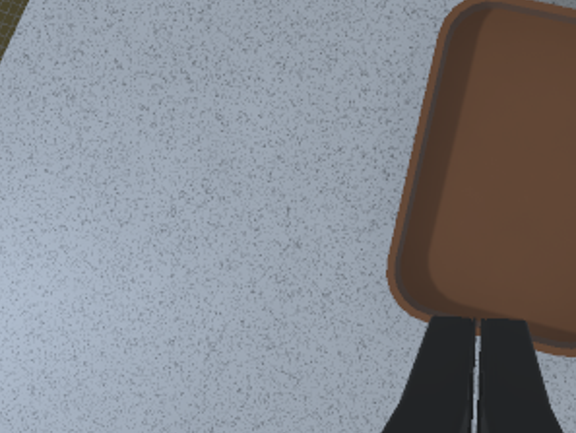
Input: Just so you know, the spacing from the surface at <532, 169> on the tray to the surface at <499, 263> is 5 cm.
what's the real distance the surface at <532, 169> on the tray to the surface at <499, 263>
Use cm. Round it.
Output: 5 cm
